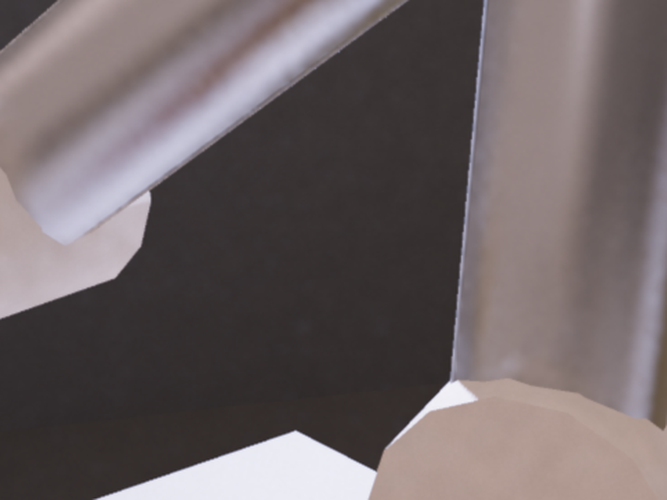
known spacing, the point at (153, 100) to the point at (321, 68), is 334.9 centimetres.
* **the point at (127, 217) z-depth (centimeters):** 53.2
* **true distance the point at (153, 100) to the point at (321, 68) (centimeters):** 334.9
